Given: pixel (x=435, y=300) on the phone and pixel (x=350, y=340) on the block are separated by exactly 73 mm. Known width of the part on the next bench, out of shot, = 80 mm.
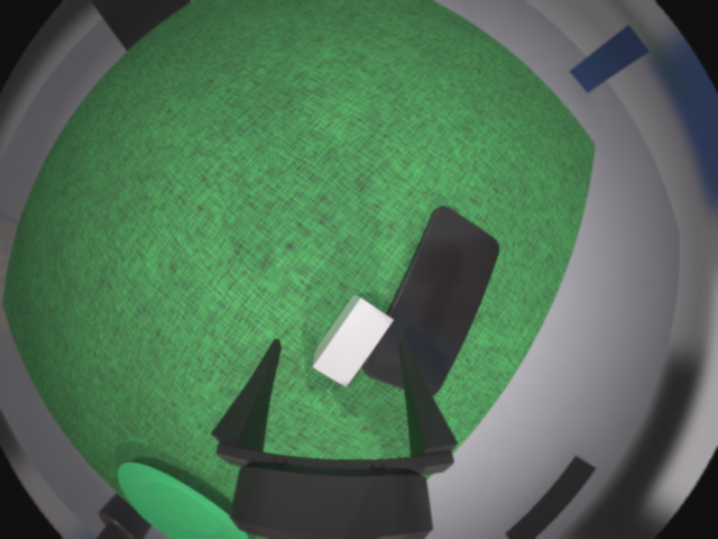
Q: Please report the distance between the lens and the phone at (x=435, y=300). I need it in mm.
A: It's 174 mm away.
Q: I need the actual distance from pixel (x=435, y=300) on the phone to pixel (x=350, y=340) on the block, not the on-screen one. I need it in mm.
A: It's 73 mm.
